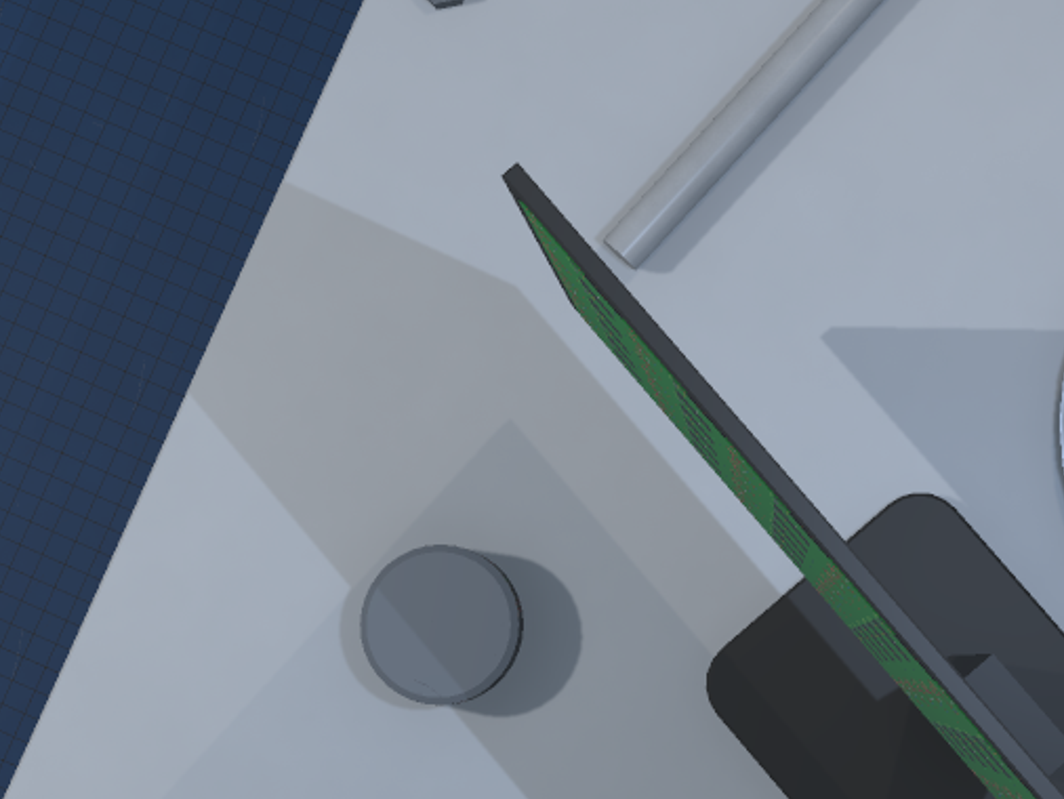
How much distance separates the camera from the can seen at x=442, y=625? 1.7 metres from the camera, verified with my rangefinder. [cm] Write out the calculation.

Depth ≈ 170.0 cm, as given
Answer: 170.0 cm
